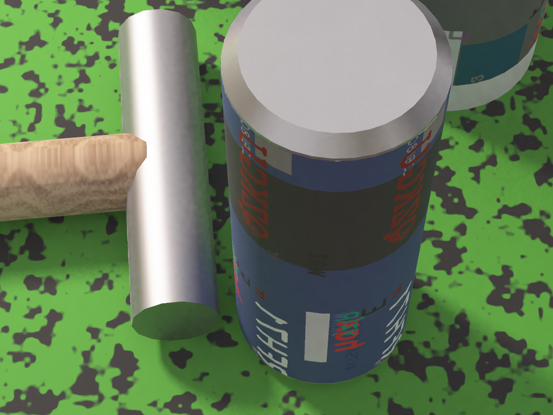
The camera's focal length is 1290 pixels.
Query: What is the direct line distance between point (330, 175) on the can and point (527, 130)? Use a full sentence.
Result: As the crow flies, point (330, 175) on the can to point (527, 130) is 6.8 inches.
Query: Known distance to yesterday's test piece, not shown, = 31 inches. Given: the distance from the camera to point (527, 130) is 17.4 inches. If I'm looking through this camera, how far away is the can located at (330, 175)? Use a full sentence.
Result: The camera is separated from the can located at (330, 175) by 11.3 inches.
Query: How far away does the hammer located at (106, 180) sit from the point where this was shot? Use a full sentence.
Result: Relative to the camera, the hammer located at (106, 180) sits at a depth of 16 inches.
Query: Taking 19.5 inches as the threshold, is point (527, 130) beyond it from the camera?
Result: No.
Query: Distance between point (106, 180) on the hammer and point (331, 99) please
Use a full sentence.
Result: The vector from point (106, 180) on the hammer to point (331, 99) has a length of 5.4 inches.
